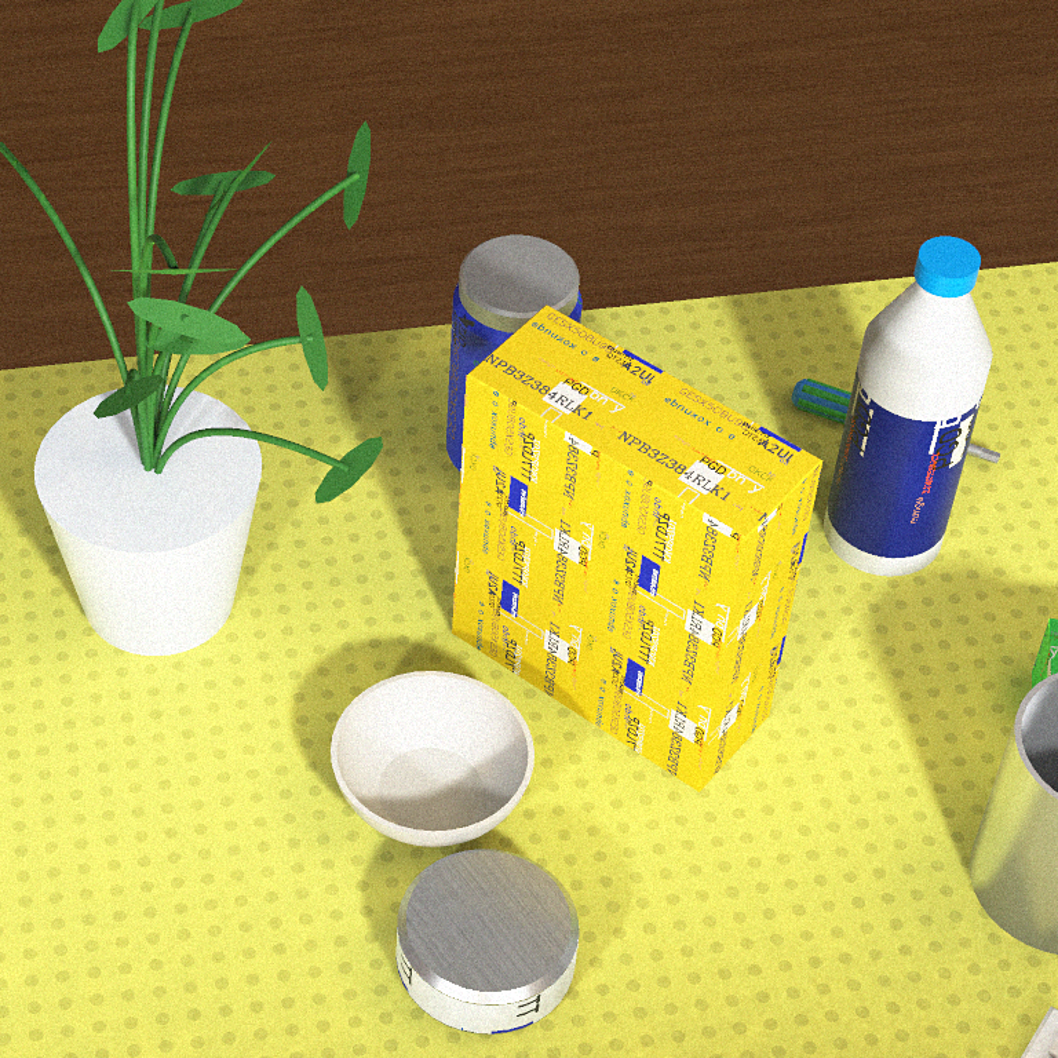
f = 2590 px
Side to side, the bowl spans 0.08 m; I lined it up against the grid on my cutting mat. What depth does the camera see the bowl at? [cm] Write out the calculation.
Physical size: about 8.0 cm, as given
Endpoints: (331, 759), (533, 759)
Apparent size = 533 - 331 = 202 px
Depth = focal length * physical size / apparent size = 2590 * 8.0 / 202 = 102.6 cm
